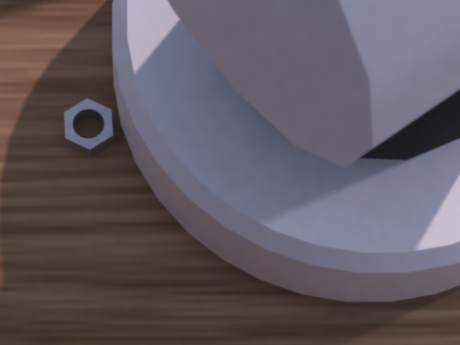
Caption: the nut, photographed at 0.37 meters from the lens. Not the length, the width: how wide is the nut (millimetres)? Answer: 10
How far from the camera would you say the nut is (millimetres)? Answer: 370
